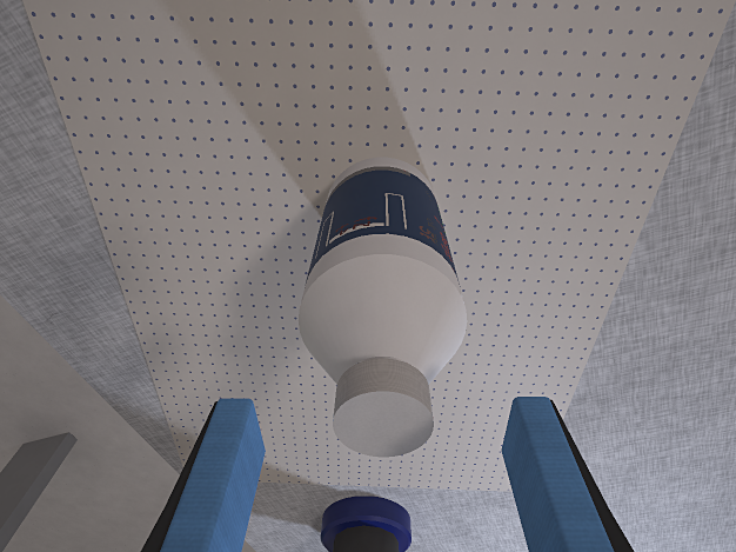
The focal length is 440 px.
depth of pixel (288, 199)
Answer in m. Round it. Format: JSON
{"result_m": 0.25}

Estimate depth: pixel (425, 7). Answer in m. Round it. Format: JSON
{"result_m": 0.2}

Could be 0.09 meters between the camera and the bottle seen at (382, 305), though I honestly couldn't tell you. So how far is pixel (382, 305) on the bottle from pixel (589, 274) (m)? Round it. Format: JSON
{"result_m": 0.19}

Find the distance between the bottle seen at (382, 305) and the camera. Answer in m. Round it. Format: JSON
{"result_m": 0.14}

